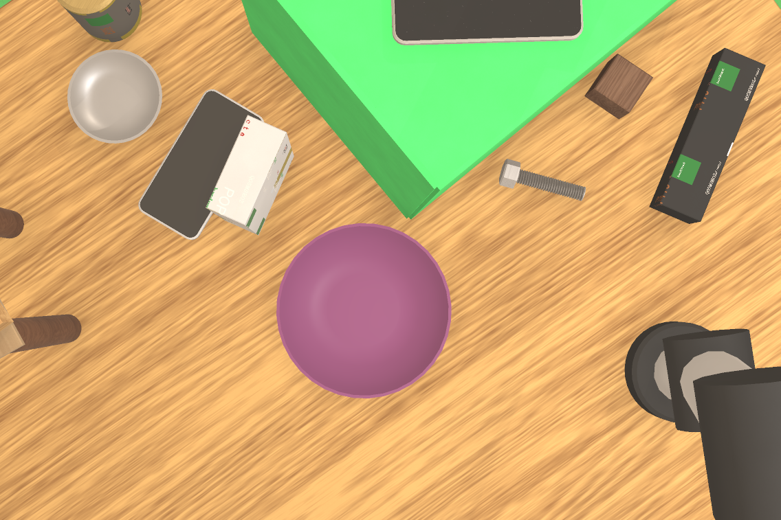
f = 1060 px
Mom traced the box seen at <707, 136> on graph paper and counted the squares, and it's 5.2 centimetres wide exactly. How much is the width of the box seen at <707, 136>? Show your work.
Actual size ≈ 5.2 cm (your figure)
So the width is 5.2 cm.
